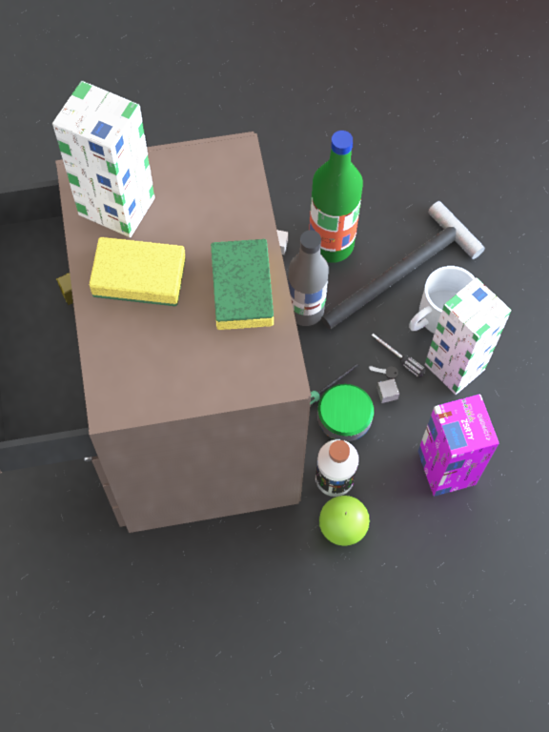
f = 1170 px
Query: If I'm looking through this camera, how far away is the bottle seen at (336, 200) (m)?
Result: 1.75 m.
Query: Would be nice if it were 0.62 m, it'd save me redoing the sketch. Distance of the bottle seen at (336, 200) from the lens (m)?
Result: 1.75 m.
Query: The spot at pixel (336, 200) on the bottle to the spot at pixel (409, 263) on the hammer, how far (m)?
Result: 0.21 m.
